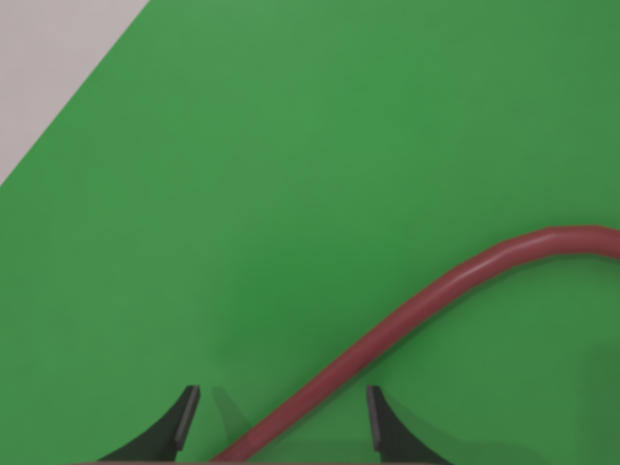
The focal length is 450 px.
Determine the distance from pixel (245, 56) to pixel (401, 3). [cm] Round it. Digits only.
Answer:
4
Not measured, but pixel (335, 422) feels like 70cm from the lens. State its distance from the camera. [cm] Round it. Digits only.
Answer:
13
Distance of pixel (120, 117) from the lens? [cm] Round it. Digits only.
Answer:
11
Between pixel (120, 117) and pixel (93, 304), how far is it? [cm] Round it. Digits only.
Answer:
6
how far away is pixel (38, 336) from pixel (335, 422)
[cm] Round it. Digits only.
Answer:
10
